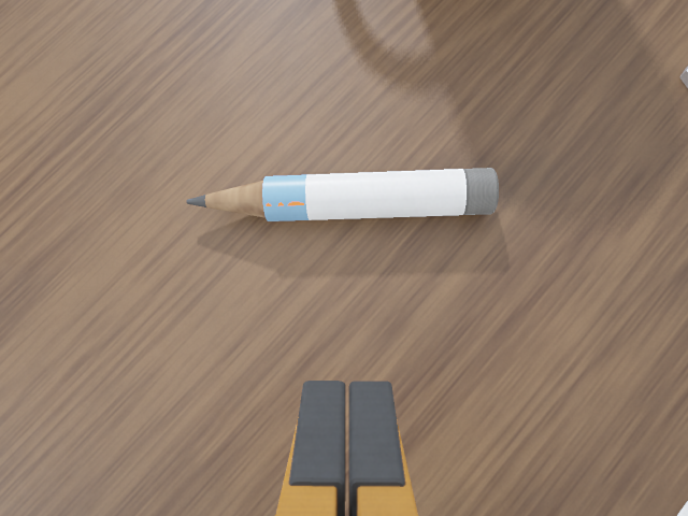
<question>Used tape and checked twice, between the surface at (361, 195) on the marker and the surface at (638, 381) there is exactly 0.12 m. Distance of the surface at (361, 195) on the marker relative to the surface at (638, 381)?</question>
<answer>0.12 m</answer>
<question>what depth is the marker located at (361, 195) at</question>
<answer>0.18 m</answer>
